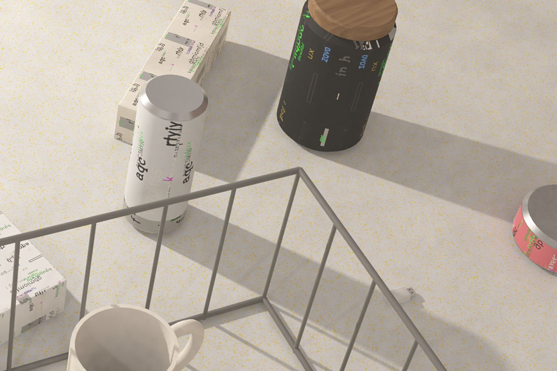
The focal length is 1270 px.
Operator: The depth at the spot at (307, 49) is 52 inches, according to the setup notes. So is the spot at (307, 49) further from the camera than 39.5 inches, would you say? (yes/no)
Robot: yes
